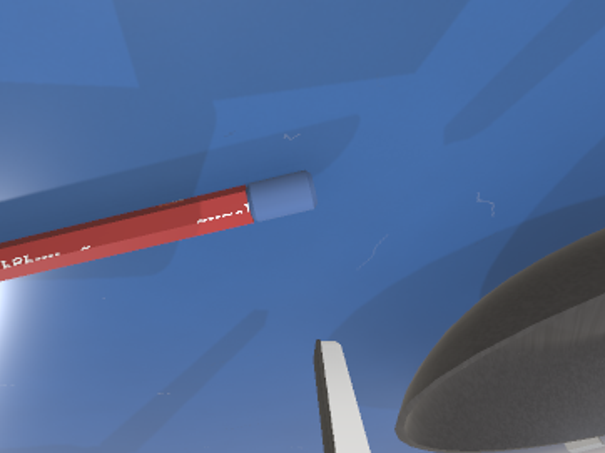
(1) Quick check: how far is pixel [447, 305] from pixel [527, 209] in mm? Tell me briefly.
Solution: They're about 50 mm apart.
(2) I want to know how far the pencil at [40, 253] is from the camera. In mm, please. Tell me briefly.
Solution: About 97 mm.
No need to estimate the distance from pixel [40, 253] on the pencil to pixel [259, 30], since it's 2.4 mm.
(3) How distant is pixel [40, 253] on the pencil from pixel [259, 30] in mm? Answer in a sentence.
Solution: Roughly 65 mm. The 2.4 mm figure must have the wrong number or unit.
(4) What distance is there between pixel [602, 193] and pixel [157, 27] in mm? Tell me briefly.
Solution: Just about 118 mm.
